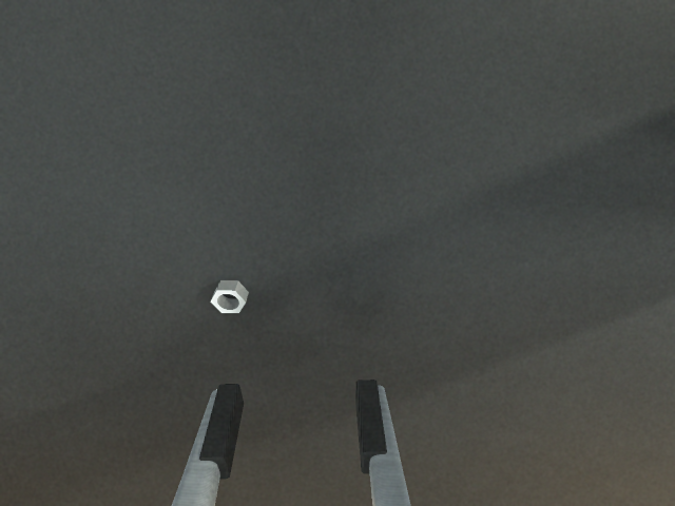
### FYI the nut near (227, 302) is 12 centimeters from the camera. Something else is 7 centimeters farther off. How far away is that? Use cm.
19 centimeters

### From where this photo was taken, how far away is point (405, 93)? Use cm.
8.5 centimeters

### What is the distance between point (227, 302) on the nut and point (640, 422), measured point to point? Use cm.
18.4 centimeters

